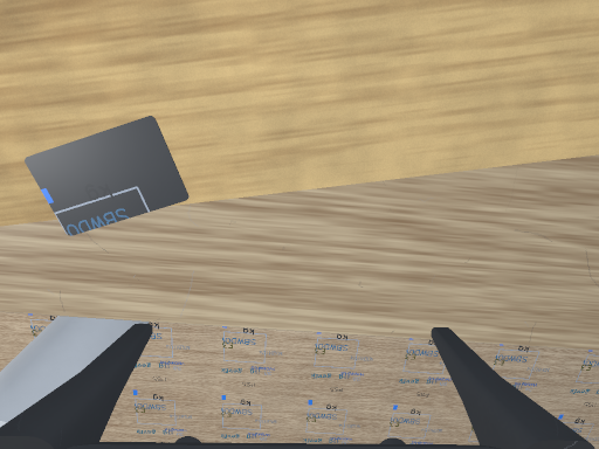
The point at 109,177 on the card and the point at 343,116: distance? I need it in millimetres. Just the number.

147

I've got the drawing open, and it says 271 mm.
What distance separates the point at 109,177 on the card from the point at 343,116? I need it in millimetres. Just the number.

271

